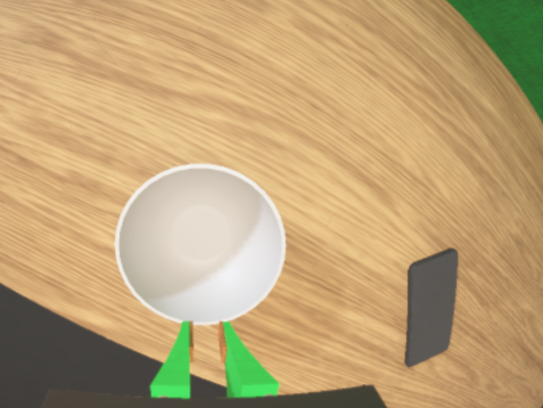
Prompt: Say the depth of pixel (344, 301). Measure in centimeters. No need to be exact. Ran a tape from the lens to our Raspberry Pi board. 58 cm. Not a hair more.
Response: about 33 cm

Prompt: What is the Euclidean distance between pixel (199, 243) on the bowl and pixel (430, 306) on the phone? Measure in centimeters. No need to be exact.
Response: about 29 cm

